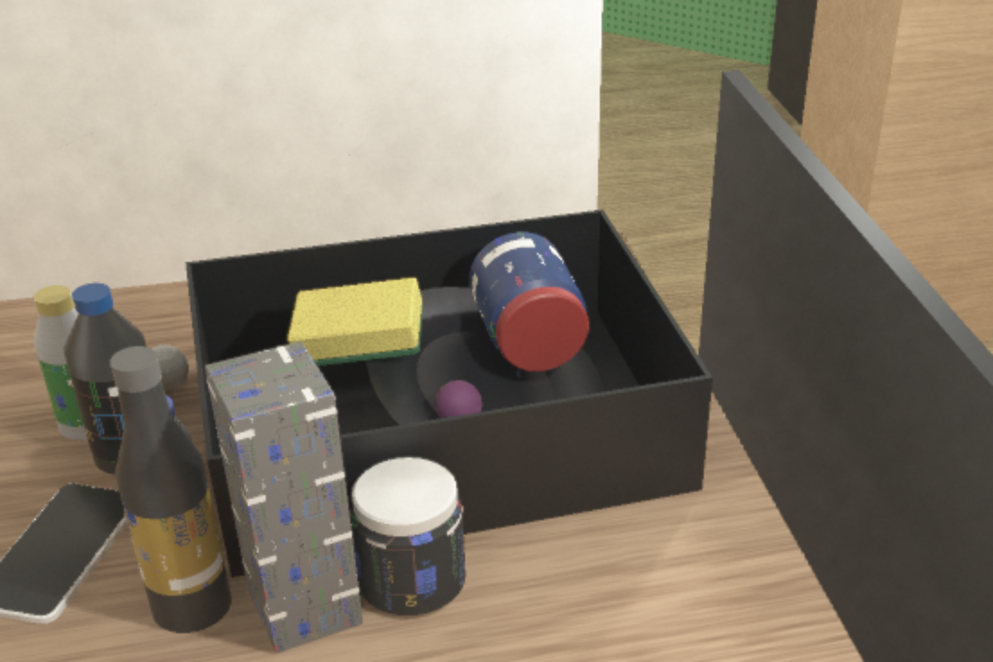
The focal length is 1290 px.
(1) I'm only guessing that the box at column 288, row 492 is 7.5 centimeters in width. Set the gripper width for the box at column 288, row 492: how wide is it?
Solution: Around 7.8 centimeters
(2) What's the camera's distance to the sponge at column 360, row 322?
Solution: Around 110.1 centimeters
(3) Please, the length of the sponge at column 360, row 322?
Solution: Around 11.2 centimeters
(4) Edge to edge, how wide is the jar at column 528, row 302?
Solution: Around 8.5 centimeters
